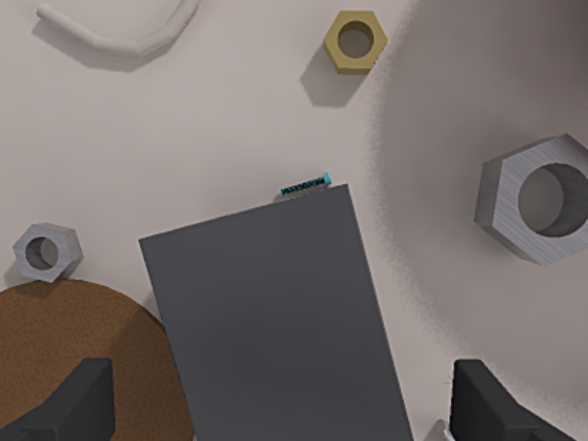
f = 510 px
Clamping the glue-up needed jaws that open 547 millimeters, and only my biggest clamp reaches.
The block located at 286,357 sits 121 millimeters from the camera.
